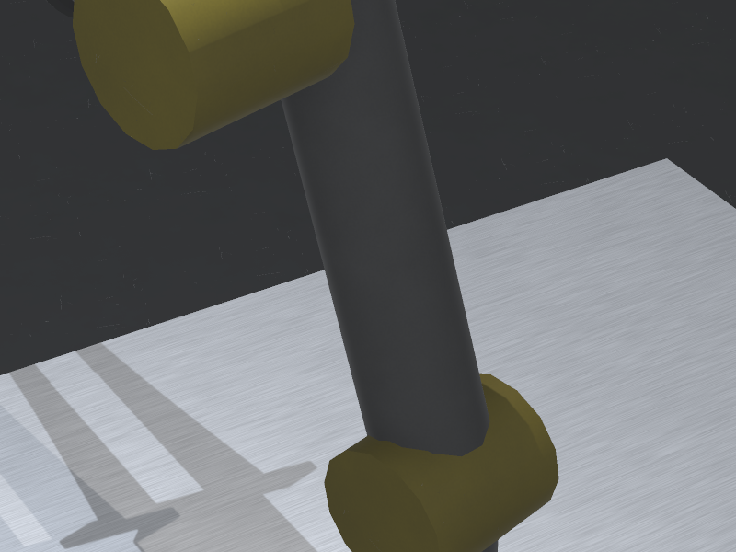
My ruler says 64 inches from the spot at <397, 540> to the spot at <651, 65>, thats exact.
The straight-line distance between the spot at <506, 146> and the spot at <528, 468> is 55.6 inches.
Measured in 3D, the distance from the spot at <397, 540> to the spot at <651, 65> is 64 inches.
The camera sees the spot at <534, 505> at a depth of 21.3 inches.
